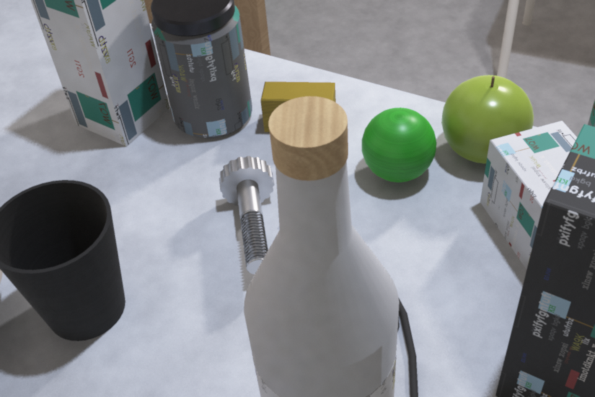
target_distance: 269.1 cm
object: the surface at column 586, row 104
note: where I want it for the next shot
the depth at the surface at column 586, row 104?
The depth of the surface at column 586, row 104 is 217.6 cm.
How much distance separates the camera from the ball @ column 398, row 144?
The distance from the camera to the ball @ column 398, row 144 is 63.2 cm.
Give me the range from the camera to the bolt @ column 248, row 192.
The range from the camera to the bolt @ column 248, row 192 is 63.5 cm.
